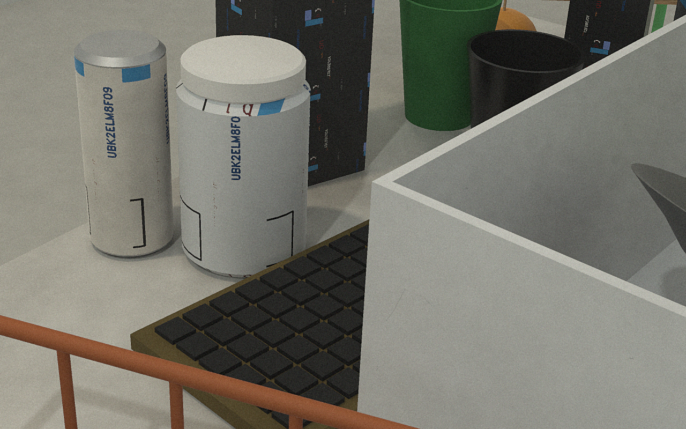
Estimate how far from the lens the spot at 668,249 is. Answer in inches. 27.9 in
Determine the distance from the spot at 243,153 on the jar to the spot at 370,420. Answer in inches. 9.8 in
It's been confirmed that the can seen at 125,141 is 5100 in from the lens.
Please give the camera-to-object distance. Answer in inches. I think there's been a mix-up: it looks like 24.8 in, not 5100 in.
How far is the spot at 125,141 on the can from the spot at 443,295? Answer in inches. 11.2 in
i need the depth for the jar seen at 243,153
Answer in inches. 24.1 in
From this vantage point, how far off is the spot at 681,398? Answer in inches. 14.1 in
